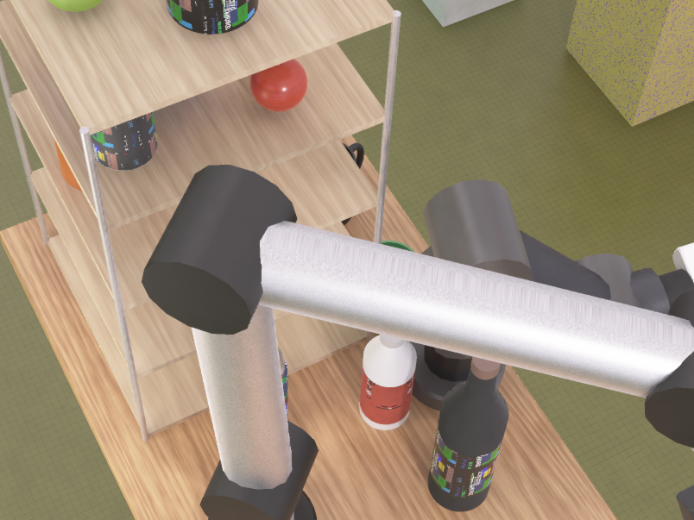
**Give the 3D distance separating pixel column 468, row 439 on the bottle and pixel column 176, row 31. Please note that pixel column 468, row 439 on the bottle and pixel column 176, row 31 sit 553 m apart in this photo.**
It looks closer to 553 millimetres, so I'd double-check that 553 m.

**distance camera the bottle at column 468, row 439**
1506 millimetres

